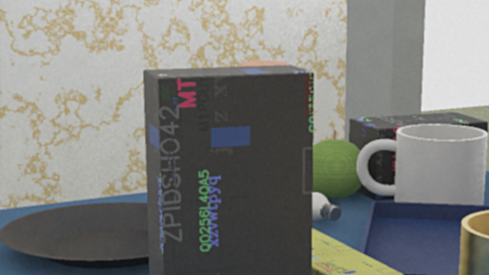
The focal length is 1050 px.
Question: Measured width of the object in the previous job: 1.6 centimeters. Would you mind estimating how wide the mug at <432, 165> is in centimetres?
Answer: Something like 11.9 centimeters.

